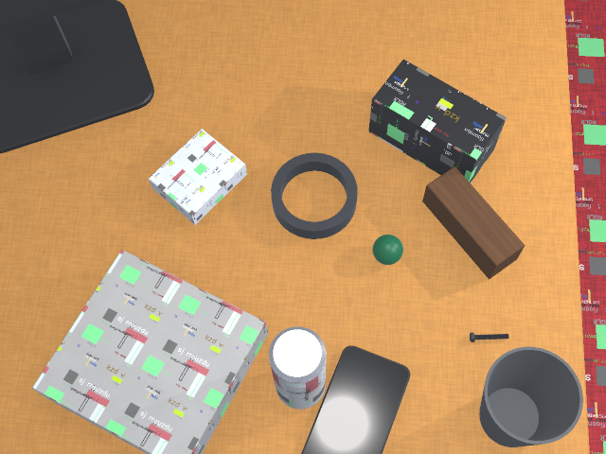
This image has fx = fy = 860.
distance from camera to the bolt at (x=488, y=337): 36 in.
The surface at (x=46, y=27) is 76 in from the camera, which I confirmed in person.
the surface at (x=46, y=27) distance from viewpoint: 76 in.
